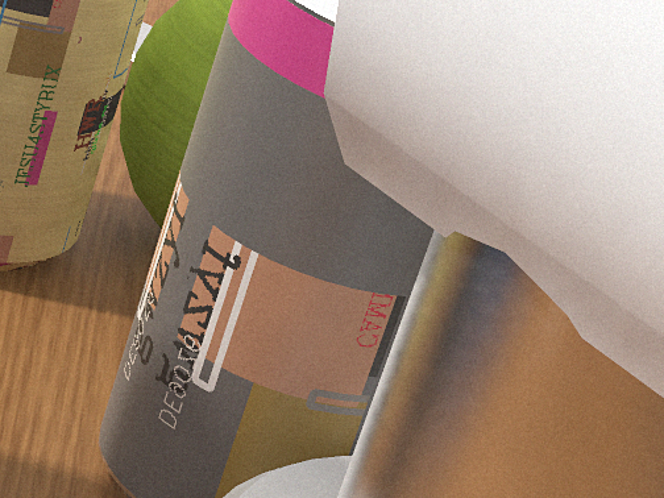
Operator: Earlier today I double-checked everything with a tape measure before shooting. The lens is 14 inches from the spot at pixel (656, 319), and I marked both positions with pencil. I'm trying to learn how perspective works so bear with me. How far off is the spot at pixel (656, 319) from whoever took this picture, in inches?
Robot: 14 inches
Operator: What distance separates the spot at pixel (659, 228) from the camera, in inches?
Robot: 13.8 inches
